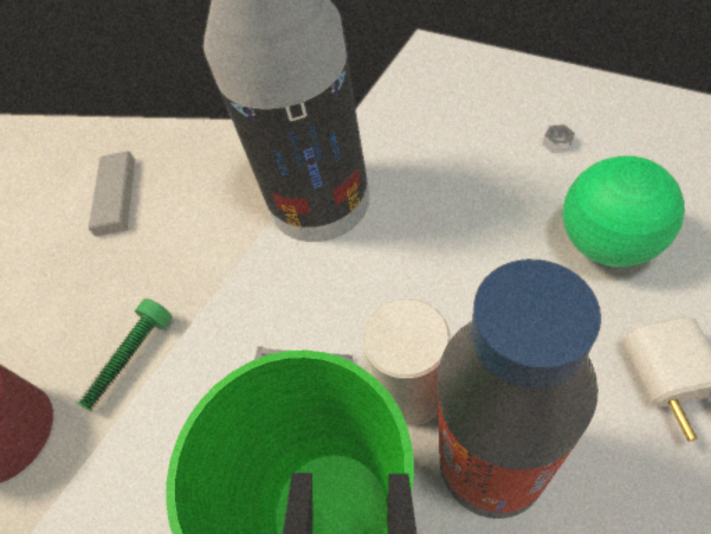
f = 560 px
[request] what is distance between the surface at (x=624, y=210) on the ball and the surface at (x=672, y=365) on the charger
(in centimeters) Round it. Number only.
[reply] 7
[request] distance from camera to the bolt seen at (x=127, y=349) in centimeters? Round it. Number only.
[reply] 30
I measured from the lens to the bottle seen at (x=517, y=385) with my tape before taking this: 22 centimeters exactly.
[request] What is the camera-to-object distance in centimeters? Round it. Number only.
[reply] 22
